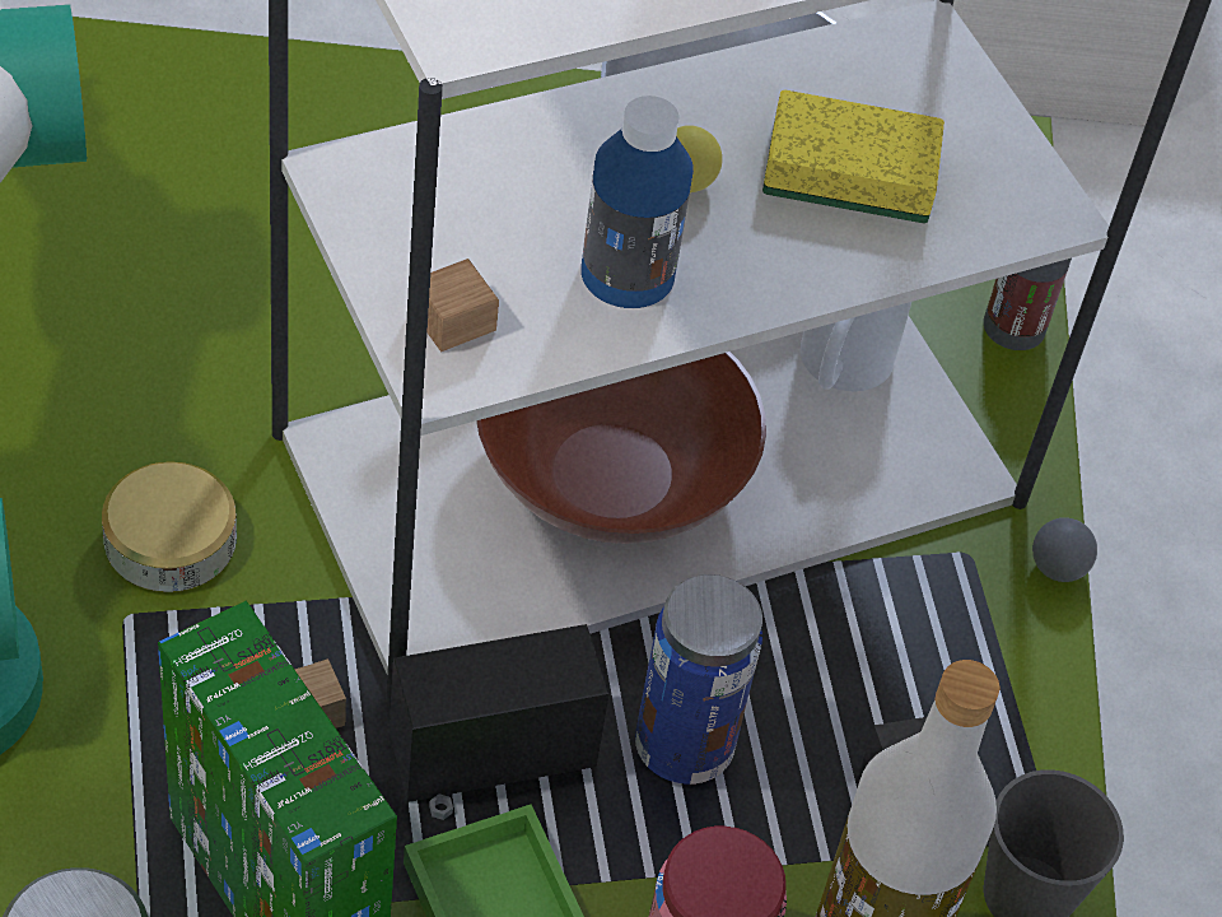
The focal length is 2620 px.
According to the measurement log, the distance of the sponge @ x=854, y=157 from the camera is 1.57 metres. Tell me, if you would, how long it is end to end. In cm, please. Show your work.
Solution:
Depth: about 157.0 cm (given)
Opposite edges: (771, 141), (937, 171)
Size in pixels = sqrt((937 - 771)^2 + (171 - 141)^2) = 169 px
Real size = depth * size in pixels / focal length = 157.0 * 169 / 2620 = 10.1 cm
